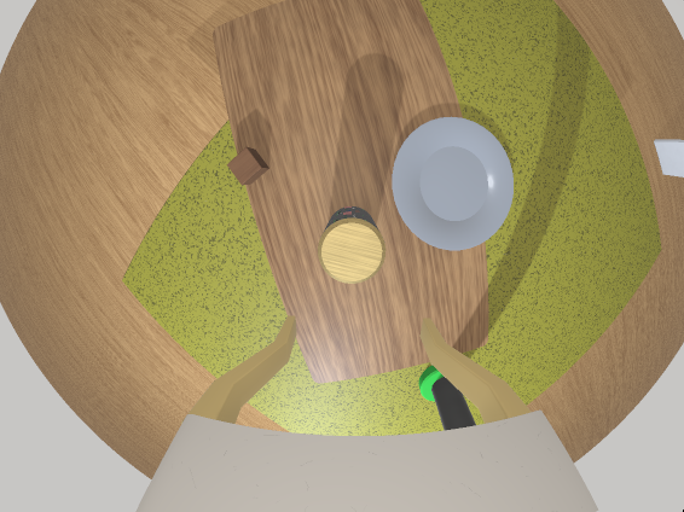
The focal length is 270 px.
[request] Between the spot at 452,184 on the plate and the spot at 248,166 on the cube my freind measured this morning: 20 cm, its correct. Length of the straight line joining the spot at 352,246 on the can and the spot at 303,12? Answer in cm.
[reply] Straight line: 26.1 cm.
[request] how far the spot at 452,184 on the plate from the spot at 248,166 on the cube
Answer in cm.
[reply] According to the information above, 20 cm.
